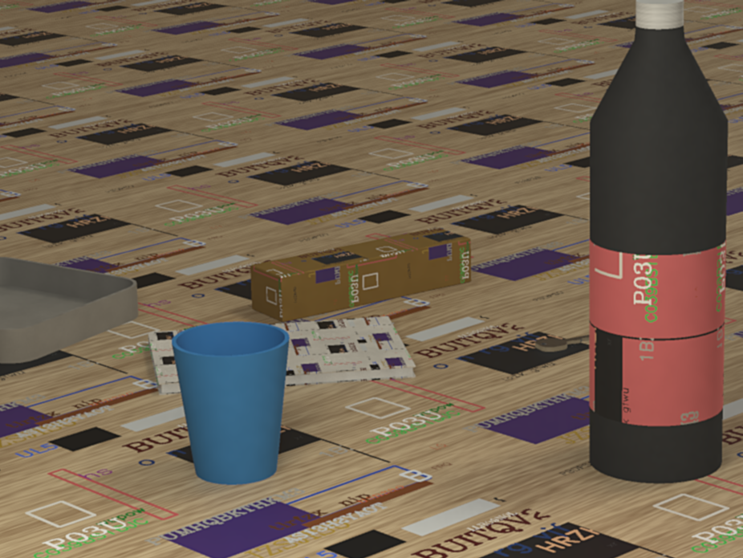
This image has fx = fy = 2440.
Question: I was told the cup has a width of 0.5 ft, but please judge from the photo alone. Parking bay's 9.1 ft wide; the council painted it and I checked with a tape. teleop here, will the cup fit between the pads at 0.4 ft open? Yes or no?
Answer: Yes

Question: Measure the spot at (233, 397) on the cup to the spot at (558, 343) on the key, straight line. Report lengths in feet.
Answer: It comes to 1.2 ft.

